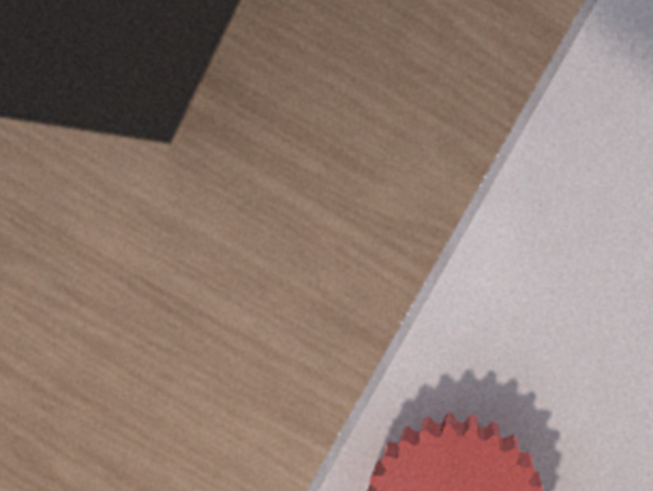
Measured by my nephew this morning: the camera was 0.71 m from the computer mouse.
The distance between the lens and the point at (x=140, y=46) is 0.87 m.
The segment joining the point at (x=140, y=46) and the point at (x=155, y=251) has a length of 0.3 m.
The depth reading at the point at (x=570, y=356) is 0.16 m.
